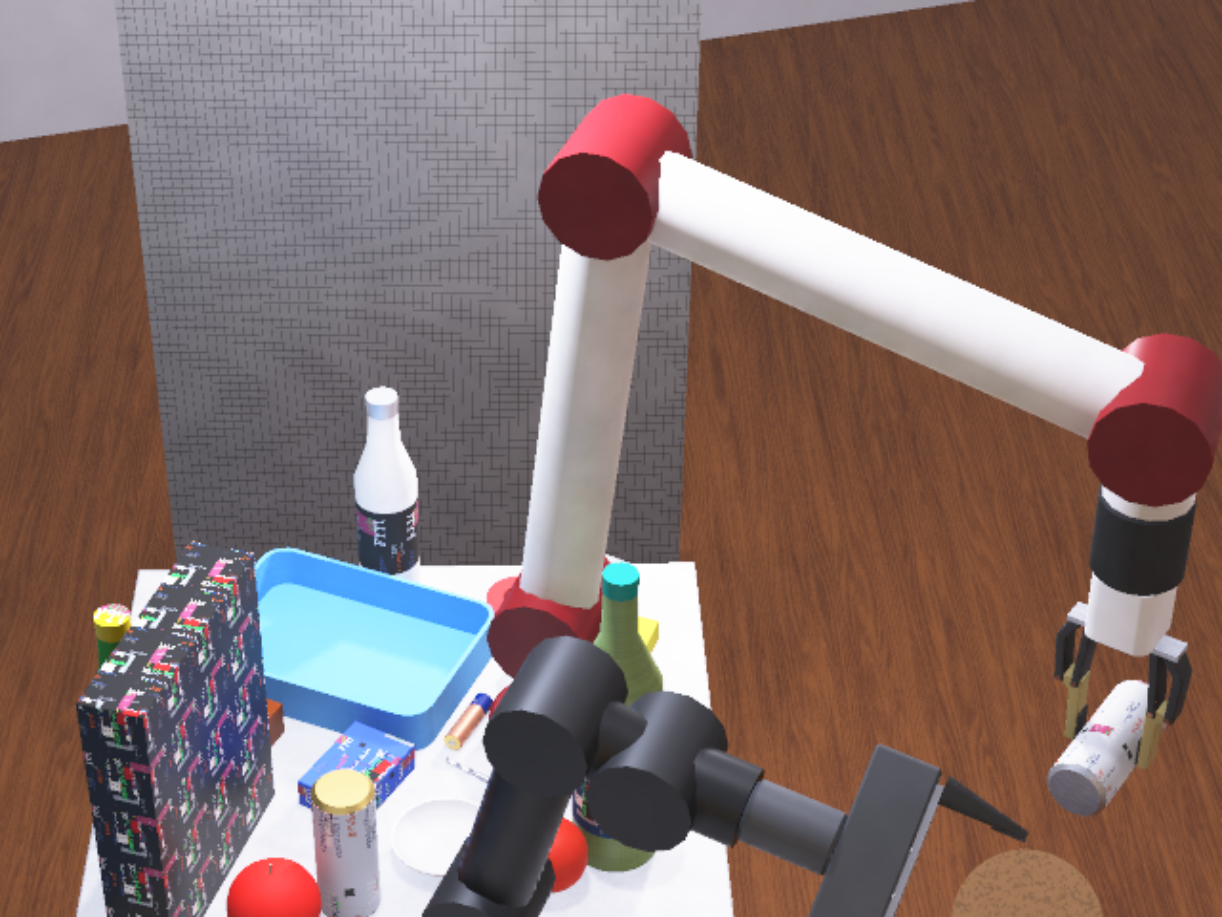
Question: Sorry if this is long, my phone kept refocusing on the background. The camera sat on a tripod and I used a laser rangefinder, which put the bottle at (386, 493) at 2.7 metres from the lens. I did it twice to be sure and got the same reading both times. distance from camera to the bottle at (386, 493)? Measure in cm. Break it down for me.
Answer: Depth ≈ 270.0 cm (from the question)
There's nothing to calculate: the depth is 270.0 cm.
